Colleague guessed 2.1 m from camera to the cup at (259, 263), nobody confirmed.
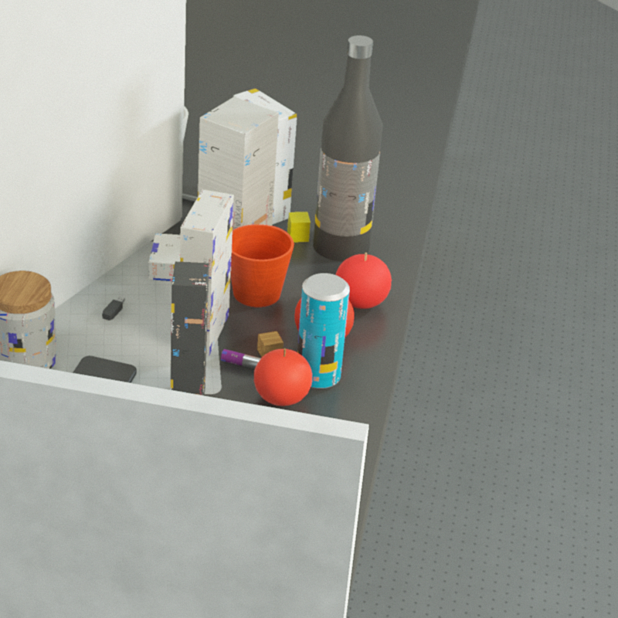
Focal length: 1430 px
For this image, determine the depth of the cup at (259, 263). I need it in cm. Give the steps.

Real size ~ 10.7 cm
Edges: (259, 307), (263, 225)
Size in pixels = sqrt((263 - 259)**2 + (307 - 225)**2) = 82 px
Depth = focal length * real size / size in pixels = 1430 * 10.7 / 82 = 186.6 cm
